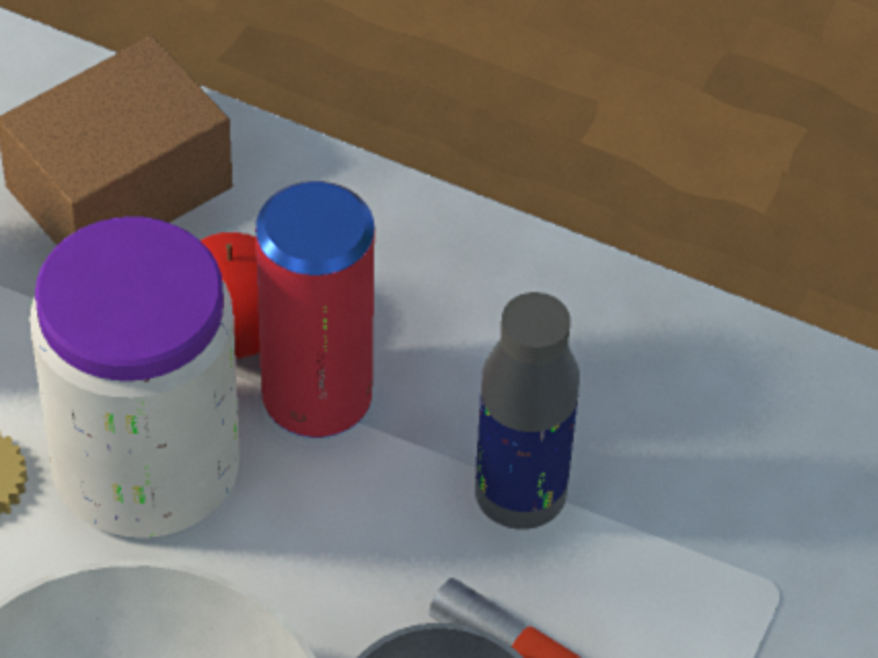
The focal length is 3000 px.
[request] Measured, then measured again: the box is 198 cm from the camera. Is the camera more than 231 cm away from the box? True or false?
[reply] false
